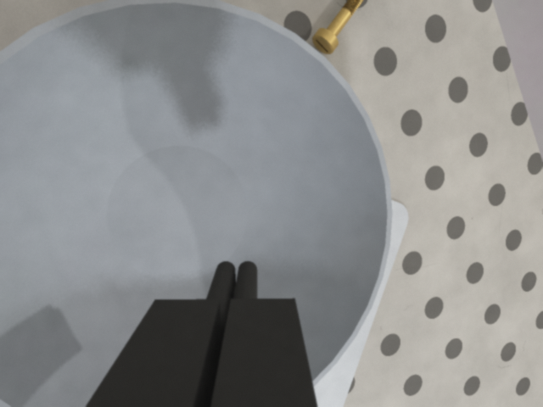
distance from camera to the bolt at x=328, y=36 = 22.6 centimeters
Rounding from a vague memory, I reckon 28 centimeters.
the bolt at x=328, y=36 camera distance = 22.6 centimeters
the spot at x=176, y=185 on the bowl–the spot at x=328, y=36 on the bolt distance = 12.4 centimeters
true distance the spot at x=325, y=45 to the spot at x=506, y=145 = 17.8 centimeters
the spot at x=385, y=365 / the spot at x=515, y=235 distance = 15.5 centimeters
